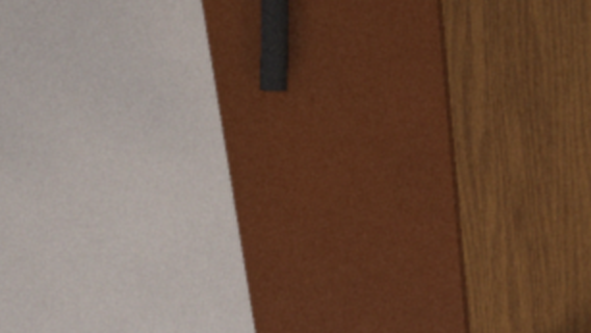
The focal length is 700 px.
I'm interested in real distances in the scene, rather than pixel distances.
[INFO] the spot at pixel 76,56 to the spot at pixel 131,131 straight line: 2 centimetres
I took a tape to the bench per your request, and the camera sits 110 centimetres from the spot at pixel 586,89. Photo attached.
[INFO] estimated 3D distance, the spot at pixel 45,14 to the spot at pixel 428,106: 10 centimetres
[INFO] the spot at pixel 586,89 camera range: 110 centimetres
